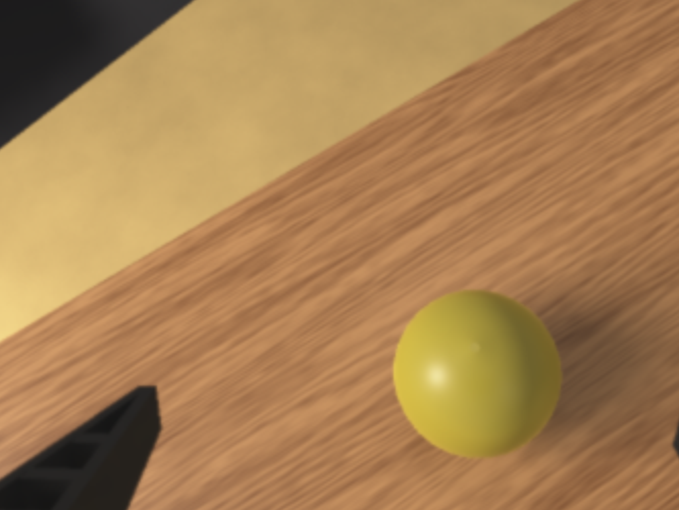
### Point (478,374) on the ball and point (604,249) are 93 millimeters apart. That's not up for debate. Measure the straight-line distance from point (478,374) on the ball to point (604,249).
93 millimeters

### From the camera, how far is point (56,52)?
1601 millimeters

